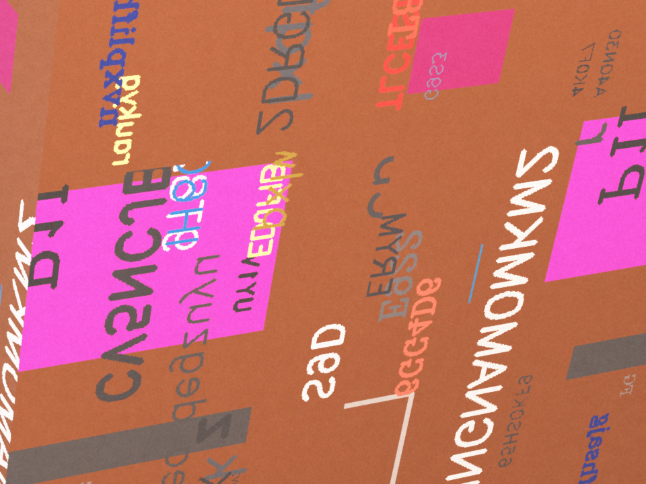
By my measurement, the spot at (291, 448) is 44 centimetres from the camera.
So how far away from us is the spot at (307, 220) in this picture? 41.2 centimetres
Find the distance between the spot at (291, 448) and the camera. 44 centimetres
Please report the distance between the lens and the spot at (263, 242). 41 centimetres
